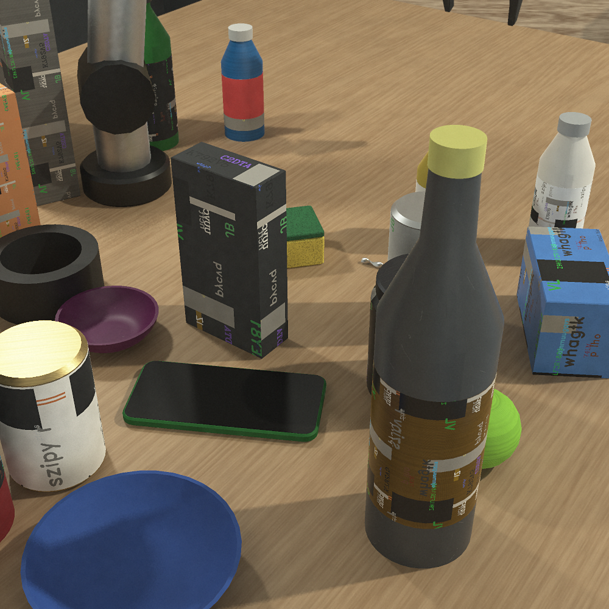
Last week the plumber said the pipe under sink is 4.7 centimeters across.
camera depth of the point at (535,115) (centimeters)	124.4
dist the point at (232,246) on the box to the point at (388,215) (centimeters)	30.7
